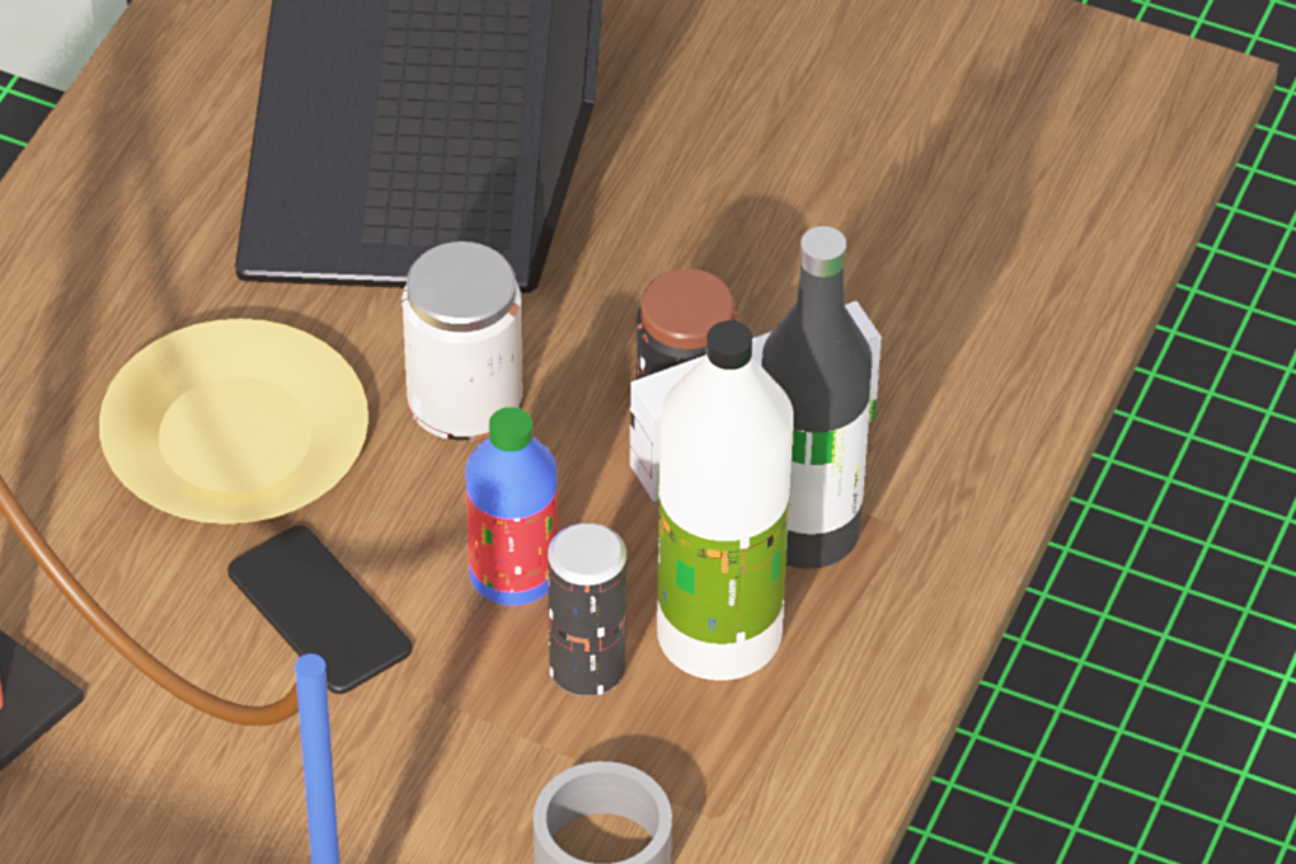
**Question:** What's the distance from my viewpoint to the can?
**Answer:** 3.14 metres

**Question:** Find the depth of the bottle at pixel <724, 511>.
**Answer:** 3.08 metres

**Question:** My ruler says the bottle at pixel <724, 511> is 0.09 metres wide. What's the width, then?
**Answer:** 0.09 metres

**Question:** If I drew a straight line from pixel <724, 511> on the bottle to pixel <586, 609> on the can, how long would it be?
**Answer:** 0.13 metres

